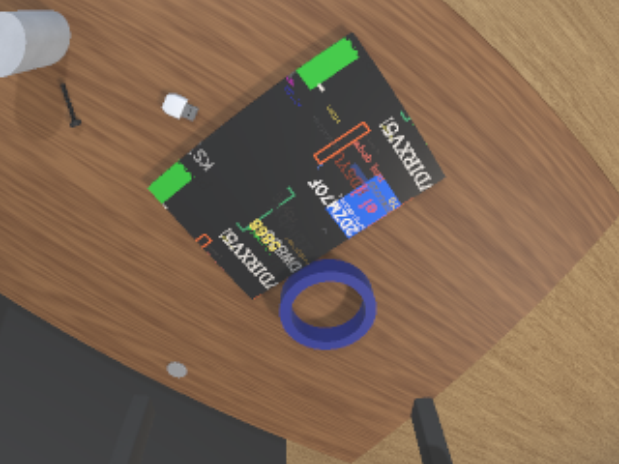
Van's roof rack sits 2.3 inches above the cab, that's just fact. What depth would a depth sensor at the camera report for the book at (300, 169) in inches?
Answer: 15.1
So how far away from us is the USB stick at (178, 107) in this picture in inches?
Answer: 14
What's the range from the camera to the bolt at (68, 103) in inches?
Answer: 13.7
